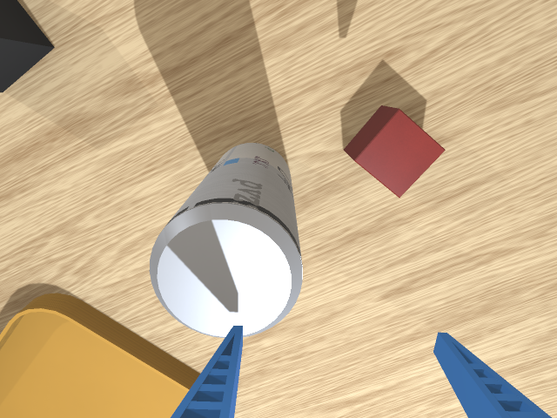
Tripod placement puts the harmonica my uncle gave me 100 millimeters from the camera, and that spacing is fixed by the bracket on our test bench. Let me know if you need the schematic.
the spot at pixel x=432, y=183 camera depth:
241 millimeters
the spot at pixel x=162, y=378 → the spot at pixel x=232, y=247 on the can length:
247 millimeters
